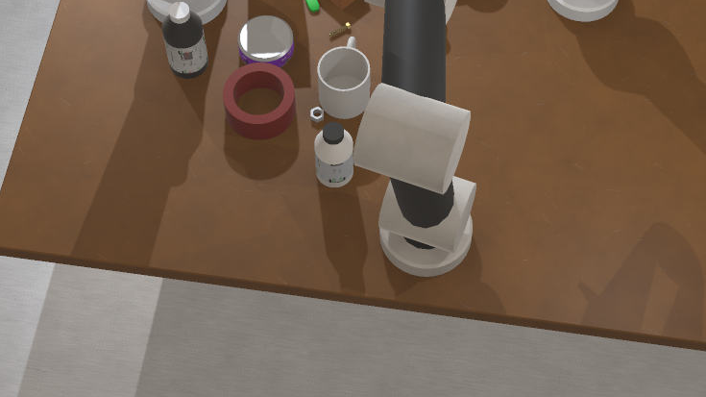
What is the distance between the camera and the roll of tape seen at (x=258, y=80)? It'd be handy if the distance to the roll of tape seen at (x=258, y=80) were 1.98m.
2.22m
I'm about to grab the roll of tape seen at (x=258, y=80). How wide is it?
0.1m
